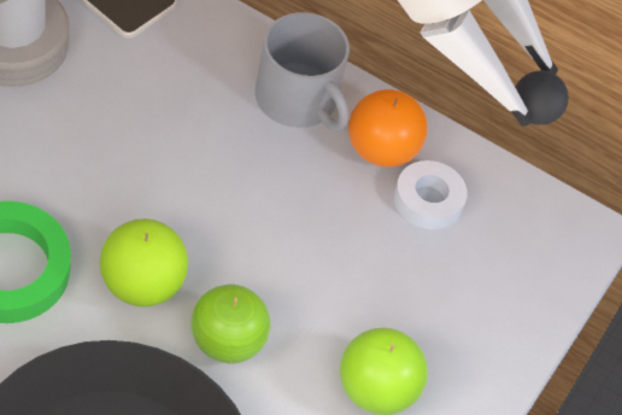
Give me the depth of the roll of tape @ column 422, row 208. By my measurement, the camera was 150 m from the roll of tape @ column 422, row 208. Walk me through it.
150 m can't be right, so I'll go by the picture.
True span ≈ 6.4 cm
Opposite edges: (396, 183), (463, 205)
Span in the image = √((463 − 396)² + (205 − 183)²) = 71 px
Focal length ≈ 1570 px
Distance from the camera = focal length × true span ÷ span in the image = 1570 × 6.4 ÷ 71 = 141.5 cm
